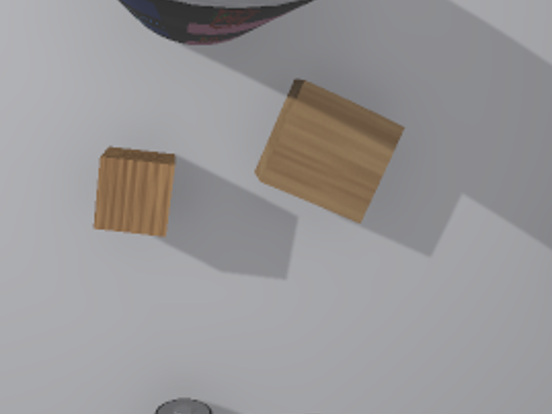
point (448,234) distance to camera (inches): 8.6
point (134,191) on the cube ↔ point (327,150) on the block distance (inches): 2.3
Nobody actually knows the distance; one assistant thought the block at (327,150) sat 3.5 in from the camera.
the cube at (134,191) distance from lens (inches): 6.9
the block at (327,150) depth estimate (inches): 7.3
